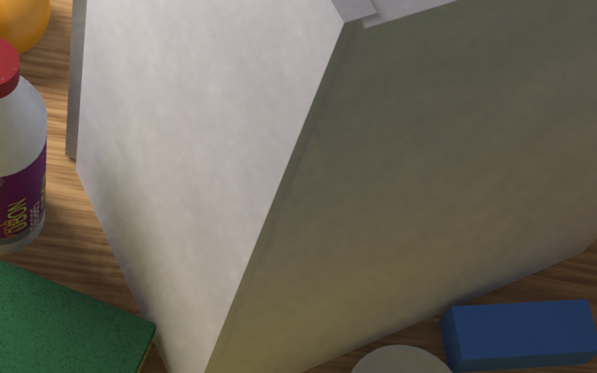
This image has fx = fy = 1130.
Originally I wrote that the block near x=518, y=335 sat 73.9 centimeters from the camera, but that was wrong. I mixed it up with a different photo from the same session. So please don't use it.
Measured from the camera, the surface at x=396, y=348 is 70.3 centimeters away.
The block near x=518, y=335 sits 71.5 centimeters from the camera.
